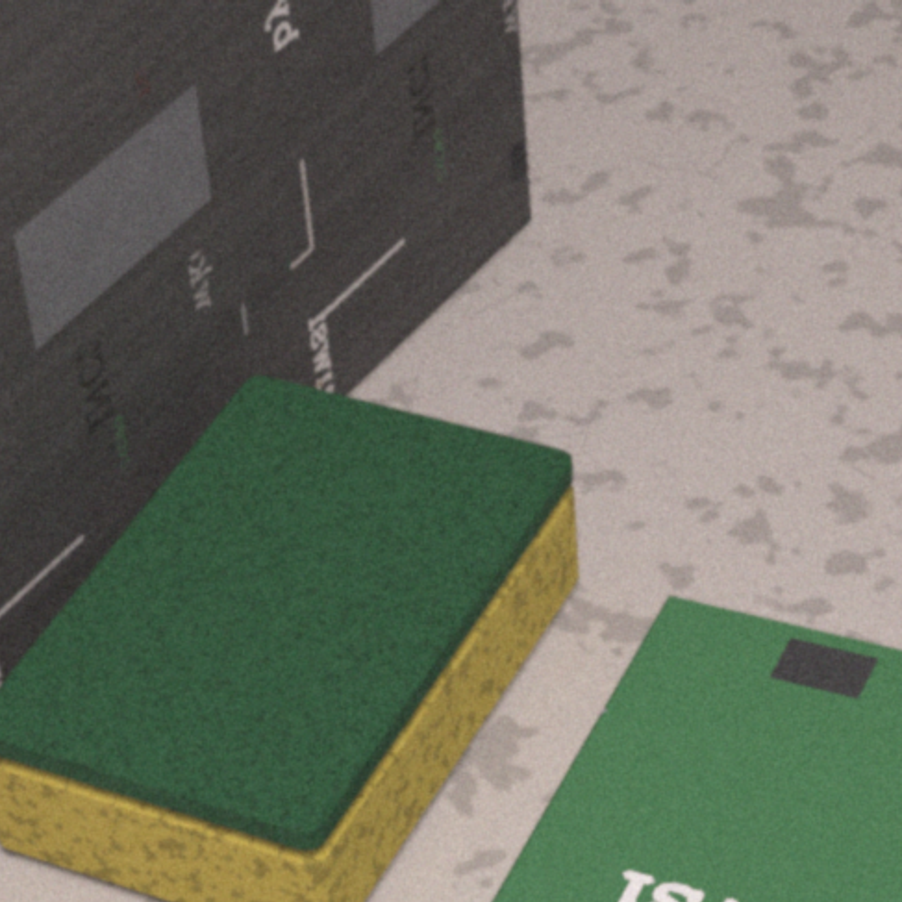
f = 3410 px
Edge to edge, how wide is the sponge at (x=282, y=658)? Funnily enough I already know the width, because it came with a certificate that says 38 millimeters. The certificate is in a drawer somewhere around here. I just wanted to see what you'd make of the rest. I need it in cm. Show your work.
True size = 3.8 cm (as stated)
No estimate is needed, so the answer is 3.8 cm.
